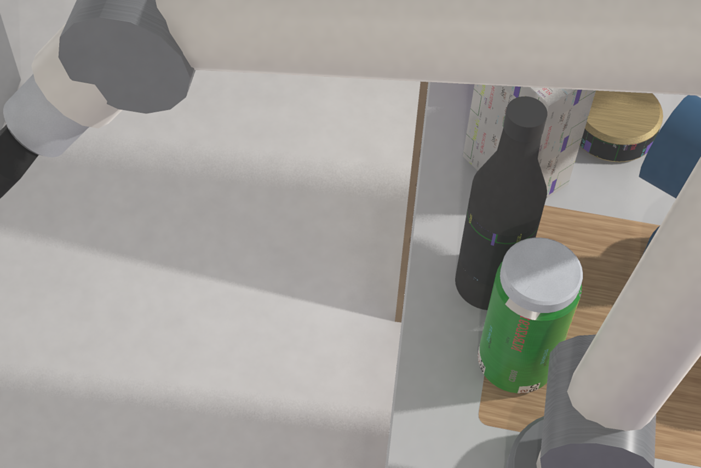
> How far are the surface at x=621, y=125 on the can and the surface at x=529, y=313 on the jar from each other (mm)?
307 millimeters
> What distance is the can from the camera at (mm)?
1087 millimeters
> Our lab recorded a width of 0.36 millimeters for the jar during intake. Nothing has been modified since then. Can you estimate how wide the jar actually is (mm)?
That 0.36 millimeters doesn't fit this picture. I'd estimate 64 millimeters.
